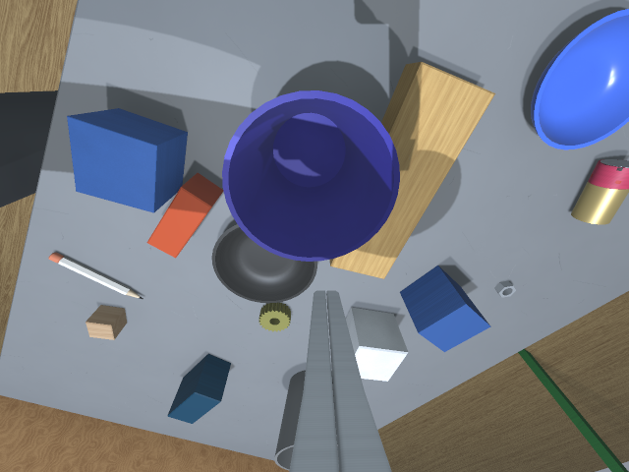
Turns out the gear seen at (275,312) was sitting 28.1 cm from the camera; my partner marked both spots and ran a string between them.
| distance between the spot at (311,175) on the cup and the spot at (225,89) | 8.7 cm |
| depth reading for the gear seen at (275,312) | 28.1 cm |
